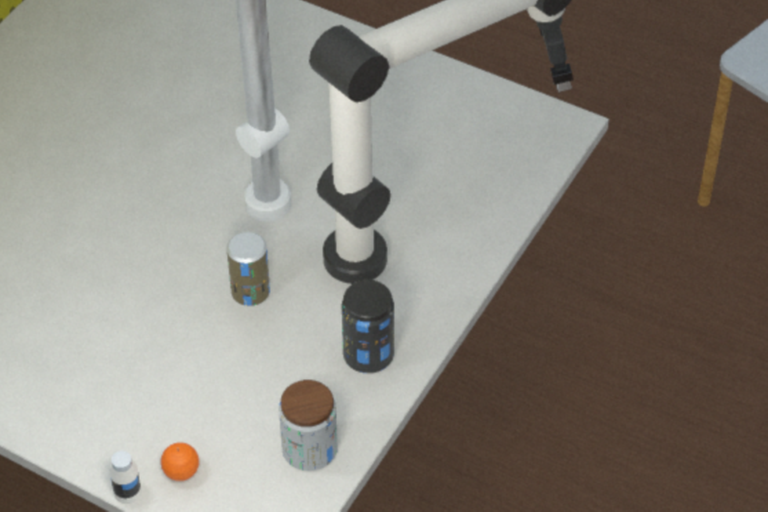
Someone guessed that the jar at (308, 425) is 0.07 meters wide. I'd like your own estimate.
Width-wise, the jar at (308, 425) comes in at 0.08 meters.
